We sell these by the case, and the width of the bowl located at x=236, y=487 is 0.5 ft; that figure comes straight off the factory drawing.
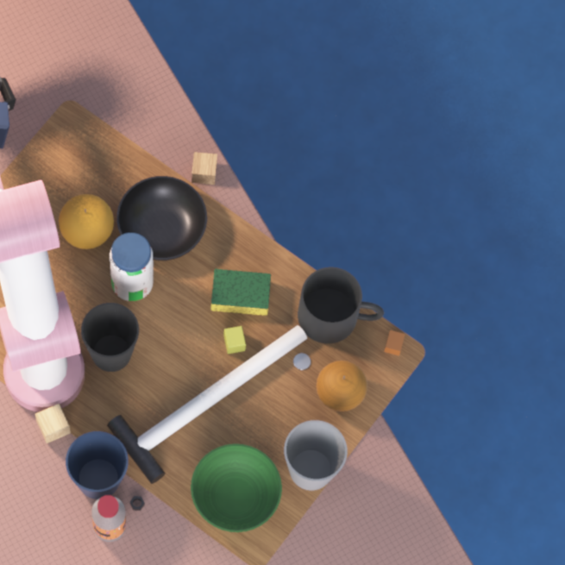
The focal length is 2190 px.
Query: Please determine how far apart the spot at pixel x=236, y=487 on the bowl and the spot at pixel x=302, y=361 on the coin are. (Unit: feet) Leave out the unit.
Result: 0.8
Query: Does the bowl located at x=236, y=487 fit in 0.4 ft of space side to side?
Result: No.
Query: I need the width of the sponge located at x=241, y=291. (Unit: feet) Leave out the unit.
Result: 0.3
